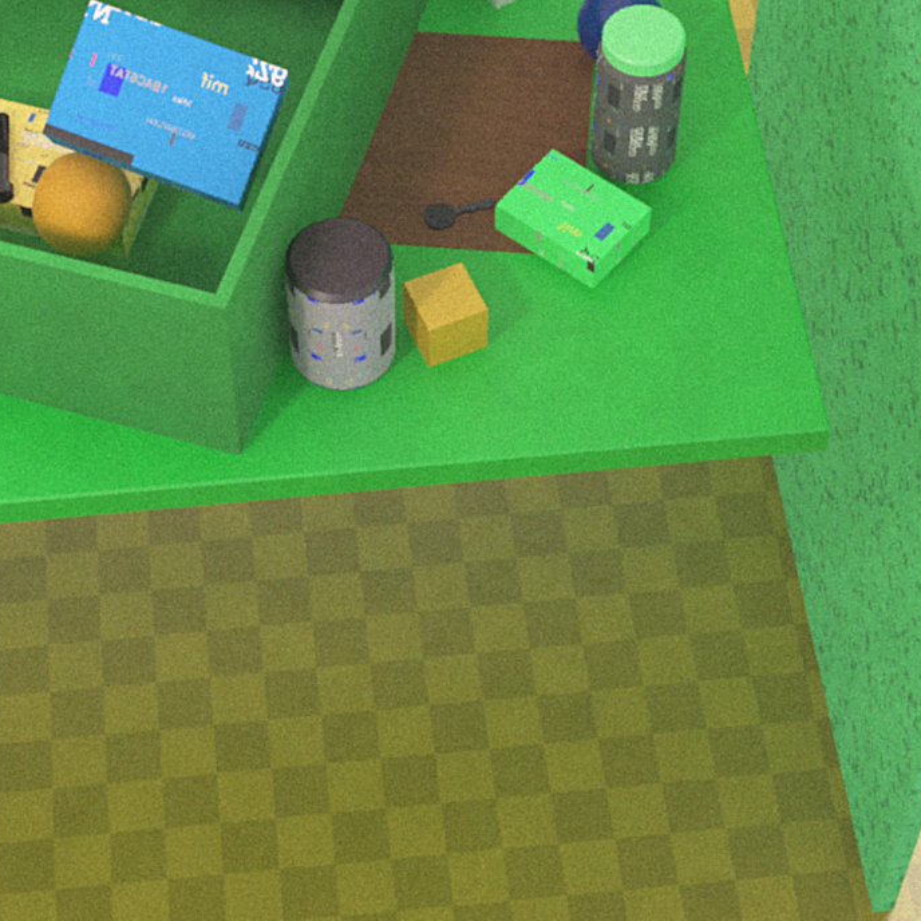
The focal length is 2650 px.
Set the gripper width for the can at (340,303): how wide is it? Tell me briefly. 0.07 m
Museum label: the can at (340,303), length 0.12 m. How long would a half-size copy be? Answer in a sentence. That comes to 0.06 m.
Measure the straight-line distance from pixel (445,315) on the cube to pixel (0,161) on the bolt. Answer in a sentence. I get 0.34 m.
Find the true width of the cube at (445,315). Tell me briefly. 0.05 m wide.
